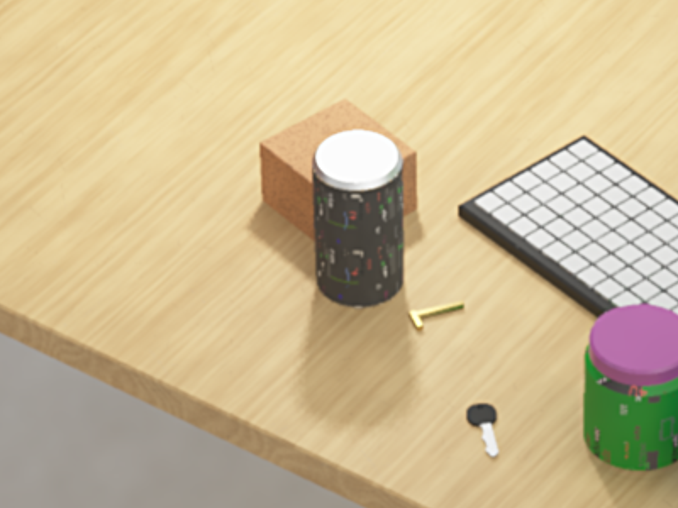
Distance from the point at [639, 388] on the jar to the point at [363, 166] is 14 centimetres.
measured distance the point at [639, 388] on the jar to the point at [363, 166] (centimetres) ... 14
